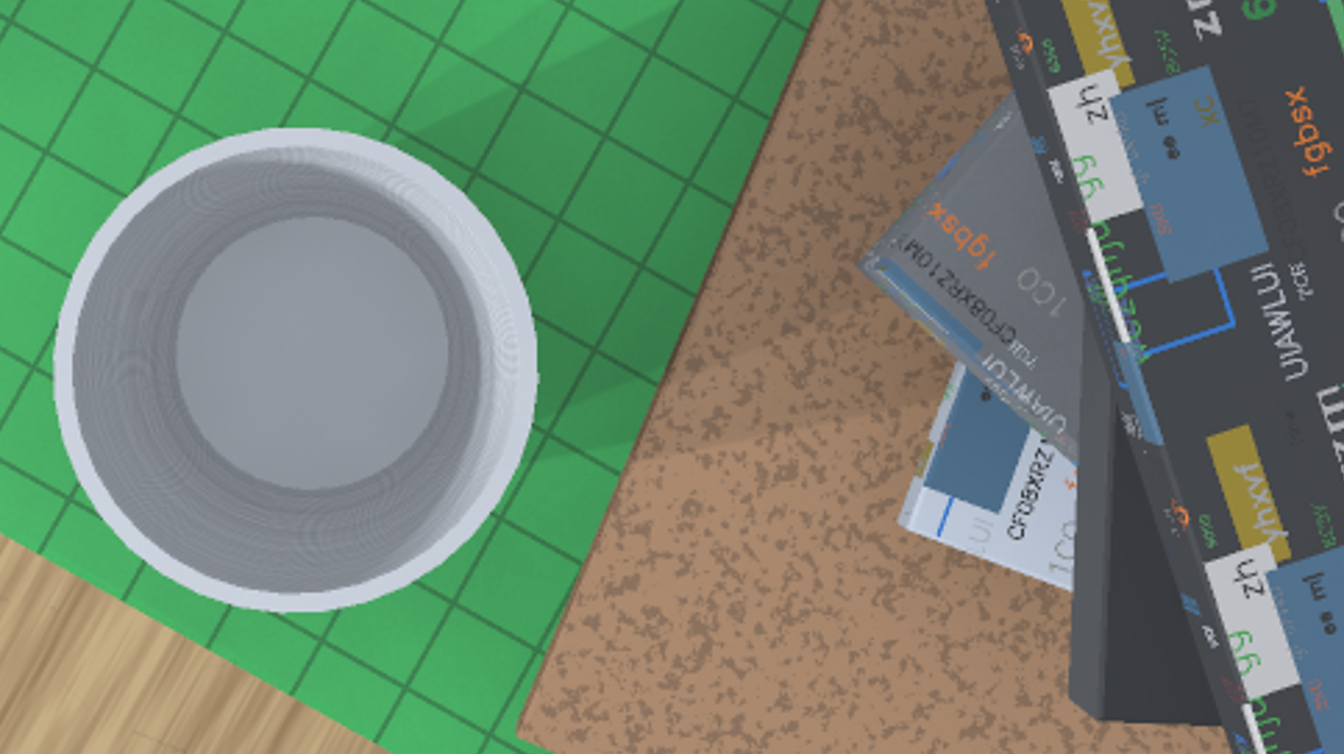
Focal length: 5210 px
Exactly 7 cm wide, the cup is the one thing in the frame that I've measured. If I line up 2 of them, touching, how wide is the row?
14 cm

